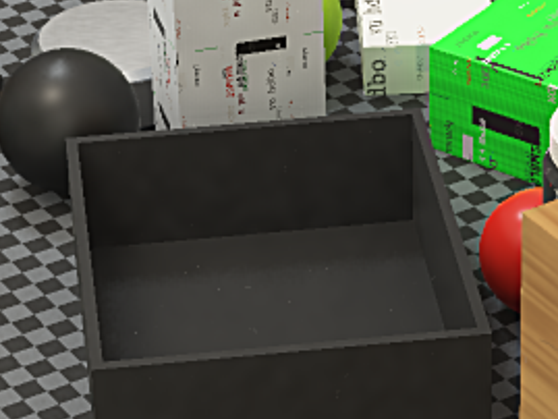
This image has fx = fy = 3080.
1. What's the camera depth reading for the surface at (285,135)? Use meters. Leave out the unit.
1.41
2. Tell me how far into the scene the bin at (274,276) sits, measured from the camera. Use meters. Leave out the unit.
1.41
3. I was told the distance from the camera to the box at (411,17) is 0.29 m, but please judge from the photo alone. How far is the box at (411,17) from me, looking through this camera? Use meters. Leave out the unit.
1.56
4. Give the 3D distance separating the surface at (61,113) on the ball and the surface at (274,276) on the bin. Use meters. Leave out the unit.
0.13
